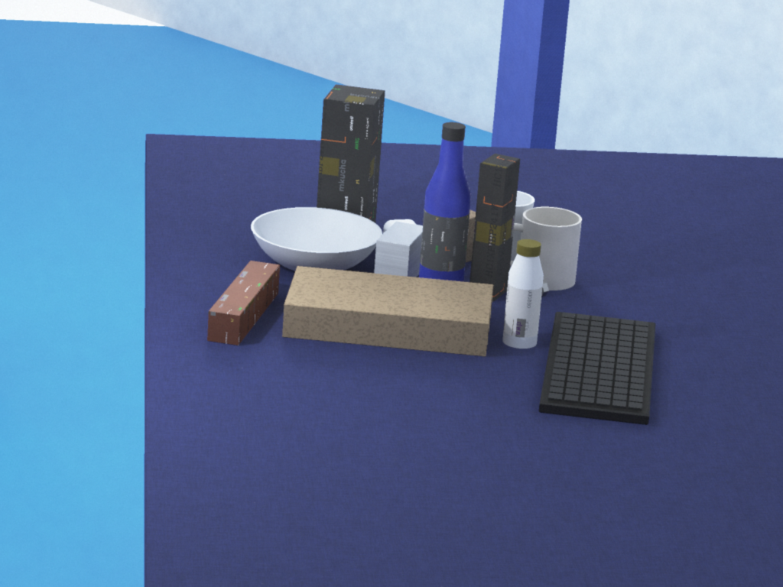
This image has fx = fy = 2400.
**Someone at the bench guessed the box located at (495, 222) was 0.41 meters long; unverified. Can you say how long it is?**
0.17 meters

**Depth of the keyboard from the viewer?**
2.95 meters

